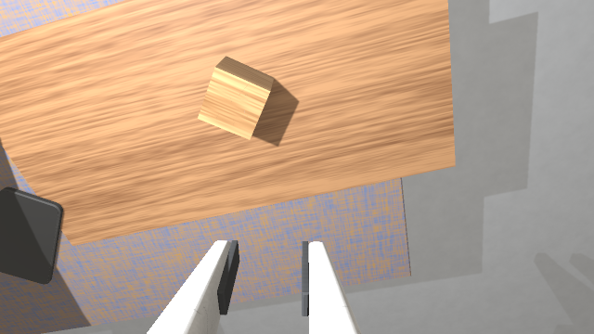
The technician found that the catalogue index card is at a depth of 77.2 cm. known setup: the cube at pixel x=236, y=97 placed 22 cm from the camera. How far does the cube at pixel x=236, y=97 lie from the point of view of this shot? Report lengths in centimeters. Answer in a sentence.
Measured from the camera, the cube at pixel x=236, y=97 is 22 cm away.

